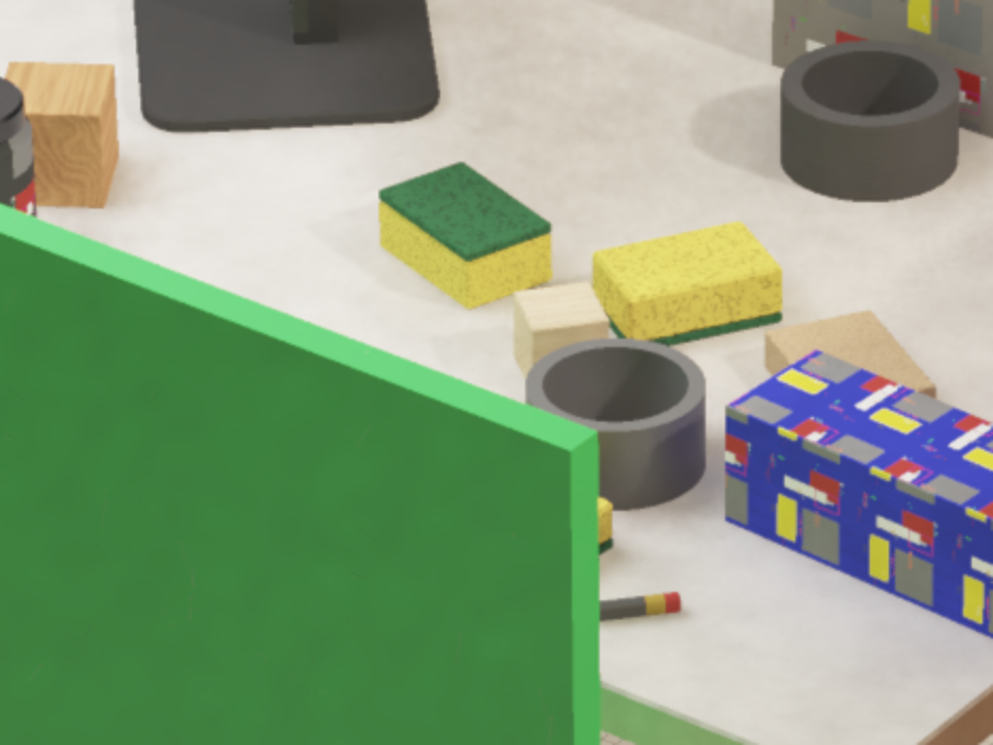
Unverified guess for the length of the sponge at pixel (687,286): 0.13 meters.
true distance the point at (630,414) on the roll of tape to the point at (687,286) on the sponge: 0.1 meters
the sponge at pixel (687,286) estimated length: 0.1 meters
